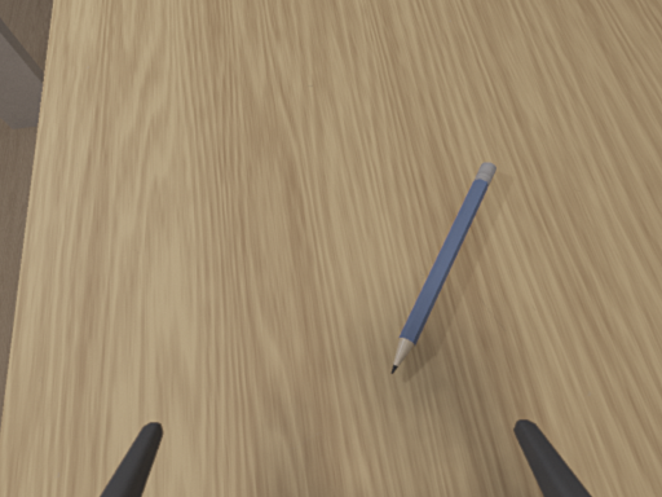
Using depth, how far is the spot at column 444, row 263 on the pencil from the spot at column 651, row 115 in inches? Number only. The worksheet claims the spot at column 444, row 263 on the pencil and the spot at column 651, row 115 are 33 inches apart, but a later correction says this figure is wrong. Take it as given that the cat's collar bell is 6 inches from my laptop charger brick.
7.1
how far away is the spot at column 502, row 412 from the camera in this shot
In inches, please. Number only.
7.8
